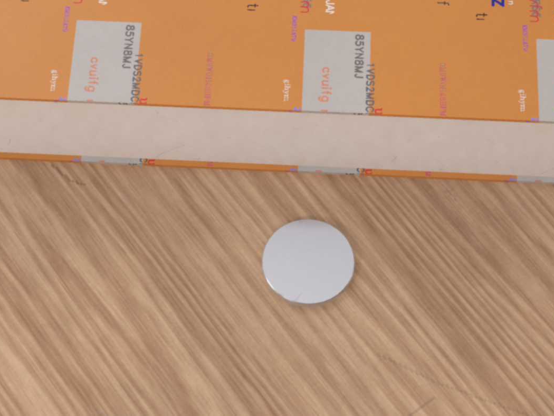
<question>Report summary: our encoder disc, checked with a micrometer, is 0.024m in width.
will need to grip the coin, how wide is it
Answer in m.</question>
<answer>roughly 0.022m</answer>
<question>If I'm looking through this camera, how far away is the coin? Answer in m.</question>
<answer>roughly 0.348m</answer>
